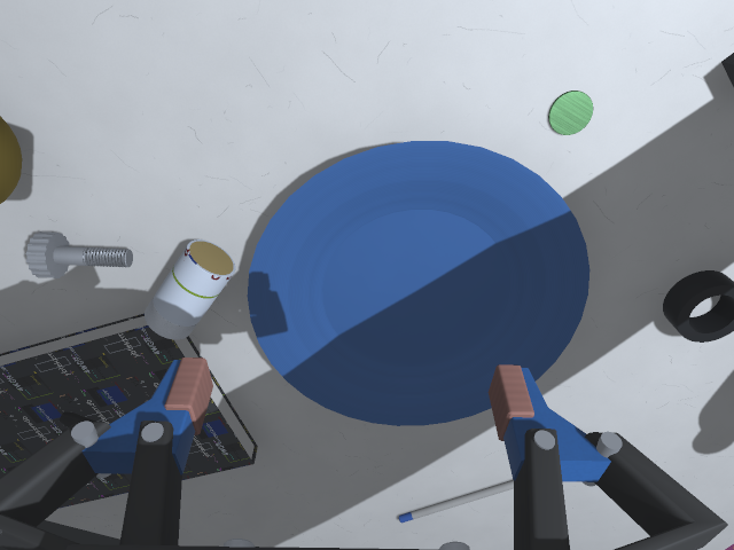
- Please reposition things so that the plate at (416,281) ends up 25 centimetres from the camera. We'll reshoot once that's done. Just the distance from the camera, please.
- The camera is 34 centimetres from the plate at (416,281).
